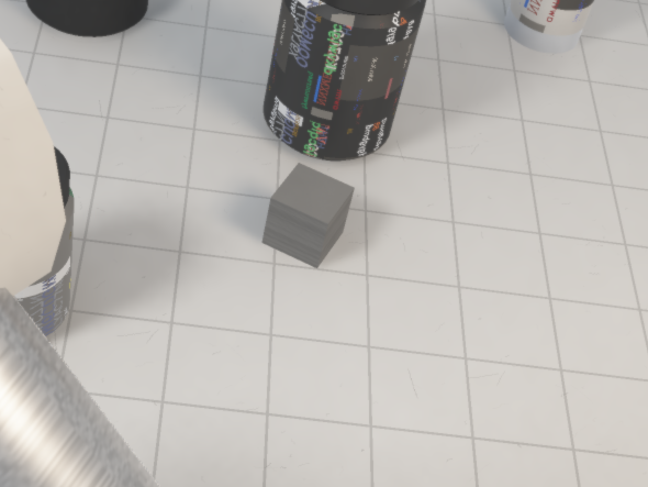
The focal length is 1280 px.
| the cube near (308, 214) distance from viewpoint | 0.69 meters |
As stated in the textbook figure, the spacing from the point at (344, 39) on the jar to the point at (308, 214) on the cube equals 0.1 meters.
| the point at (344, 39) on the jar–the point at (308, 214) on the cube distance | 0.1 meters |
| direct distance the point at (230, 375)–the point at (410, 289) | 0.12 meters |
